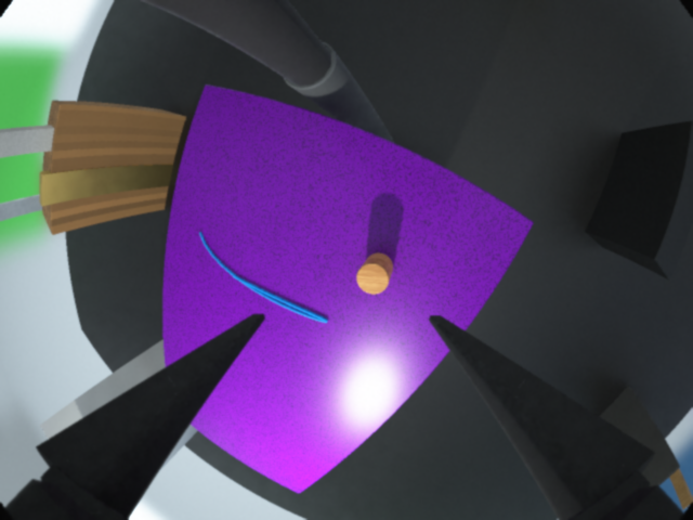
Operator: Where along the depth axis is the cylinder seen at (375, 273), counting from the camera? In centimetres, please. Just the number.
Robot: 34.1
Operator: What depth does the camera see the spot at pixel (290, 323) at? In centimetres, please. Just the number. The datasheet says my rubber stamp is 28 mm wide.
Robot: 47.2
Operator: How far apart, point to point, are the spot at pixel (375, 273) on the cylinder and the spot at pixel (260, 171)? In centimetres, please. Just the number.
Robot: 25.4
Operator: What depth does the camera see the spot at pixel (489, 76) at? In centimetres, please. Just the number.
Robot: 87.4
